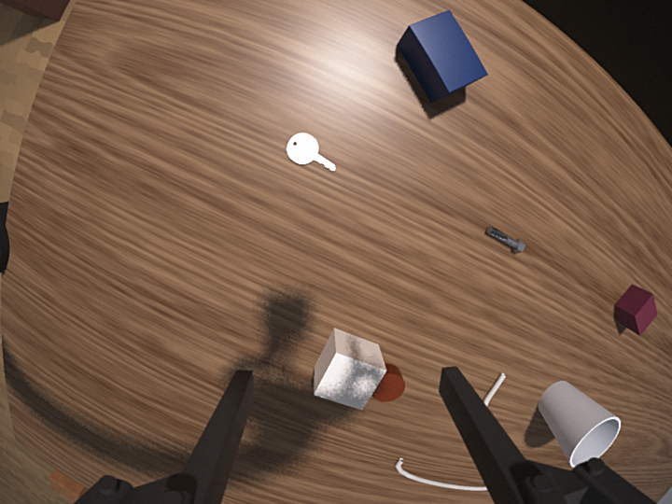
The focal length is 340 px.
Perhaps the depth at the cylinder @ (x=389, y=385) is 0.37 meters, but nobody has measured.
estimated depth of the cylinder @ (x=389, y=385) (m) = 0.318
